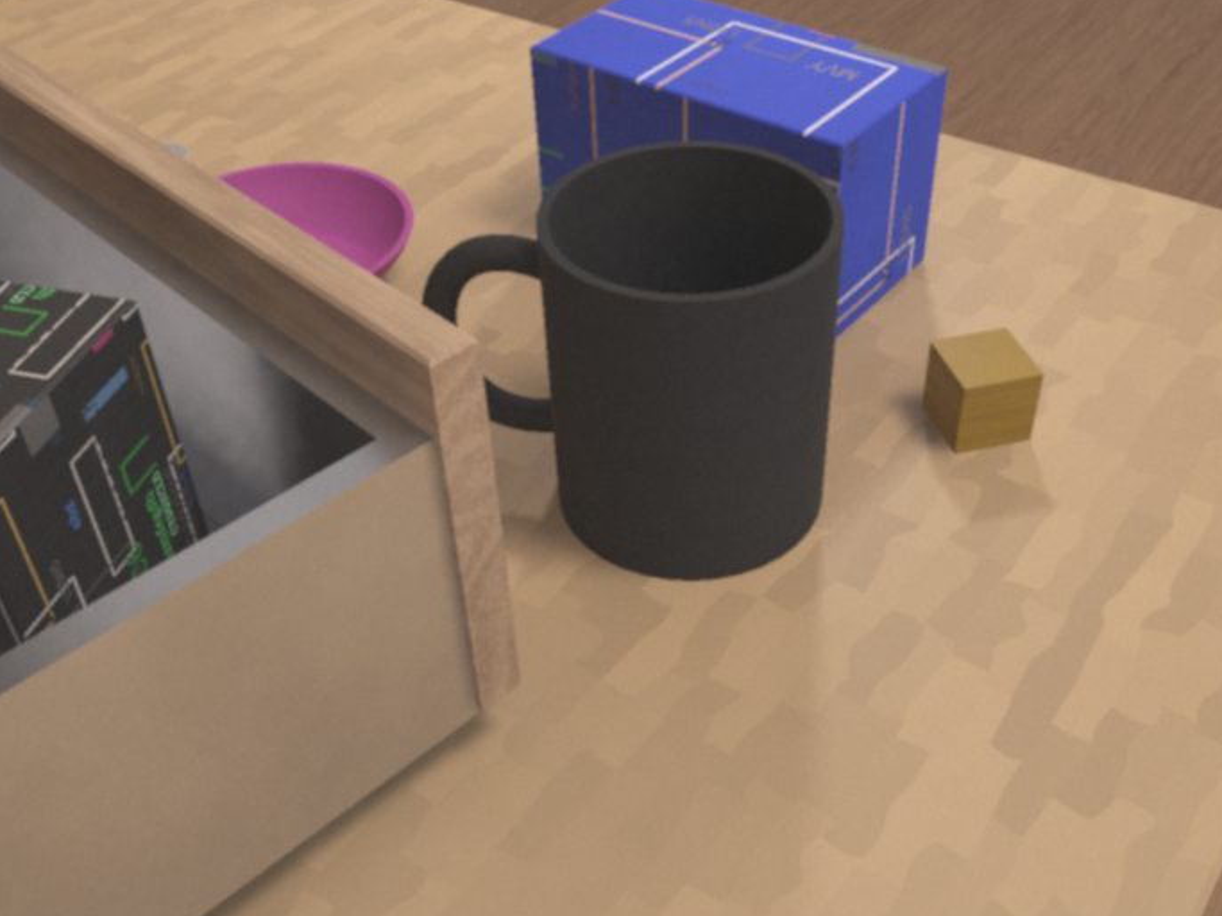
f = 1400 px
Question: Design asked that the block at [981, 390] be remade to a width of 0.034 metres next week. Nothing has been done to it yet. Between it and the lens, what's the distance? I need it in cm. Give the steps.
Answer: True size ≈ 3.7 cm
Edge pixels: (921, 401), (1041, 379)
Size in pixels = √((1041 − 921)² + (401 − 379)²) = 122 px
Depth = focal length × true size ÷ size in pixels = 1400 × 3.7 ÷ 122 = 42.5 cm
